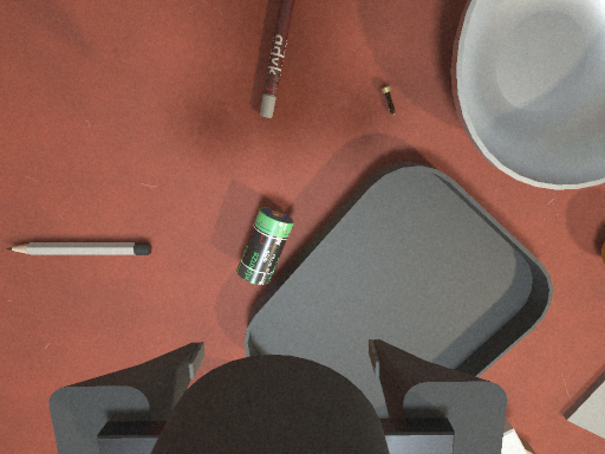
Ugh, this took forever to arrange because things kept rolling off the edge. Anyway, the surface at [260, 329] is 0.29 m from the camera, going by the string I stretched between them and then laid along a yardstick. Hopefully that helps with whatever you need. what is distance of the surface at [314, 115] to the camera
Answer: 0.244 m
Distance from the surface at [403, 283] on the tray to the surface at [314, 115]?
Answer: 0.146 m
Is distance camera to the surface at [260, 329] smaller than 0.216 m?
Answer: No
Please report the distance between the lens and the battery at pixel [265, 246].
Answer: 0.244 m
